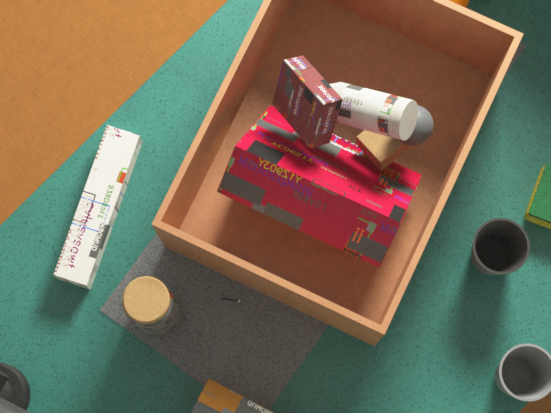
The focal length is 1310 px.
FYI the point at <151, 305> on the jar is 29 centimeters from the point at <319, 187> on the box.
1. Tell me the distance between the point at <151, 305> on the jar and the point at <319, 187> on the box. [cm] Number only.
29
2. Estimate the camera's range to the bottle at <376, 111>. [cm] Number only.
183
